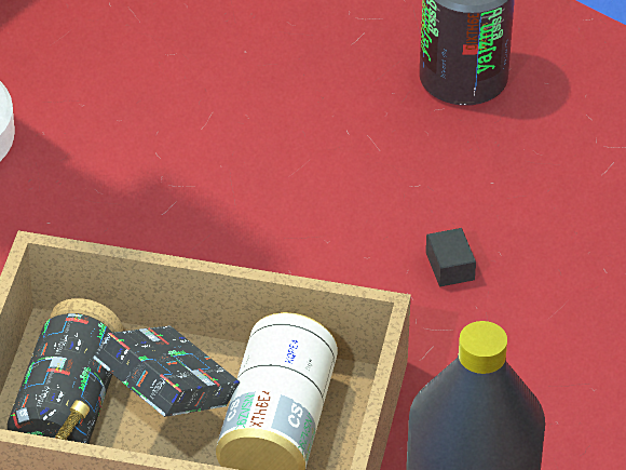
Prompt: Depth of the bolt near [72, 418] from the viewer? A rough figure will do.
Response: around 2.2 m

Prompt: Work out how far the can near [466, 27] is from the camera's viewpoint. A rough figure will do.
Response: around 2.4 m

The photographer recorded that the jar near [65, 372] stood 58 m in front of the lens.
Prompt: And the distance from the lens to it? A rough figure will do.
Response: That 58 m doesn't fit this picture. I'd estimate 2.2 m.

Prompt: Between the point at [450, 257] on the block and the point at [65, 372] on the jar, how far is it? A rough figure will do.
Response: around 0.3 m

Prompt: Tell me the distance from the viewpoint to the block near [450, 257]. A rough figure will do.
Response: around 2.3 m

